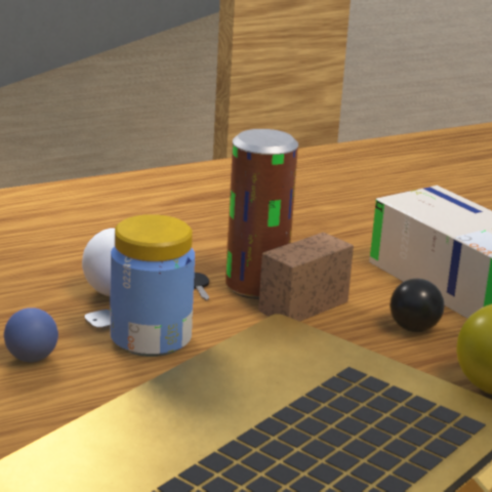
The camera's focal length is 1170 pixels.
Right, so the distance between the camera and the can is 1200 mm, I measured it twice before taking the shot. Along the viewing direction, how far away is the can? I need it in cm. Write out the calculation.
Depth = 120.0 cm, as given
There's nothing to calculate: the depth is 120.0 cm.
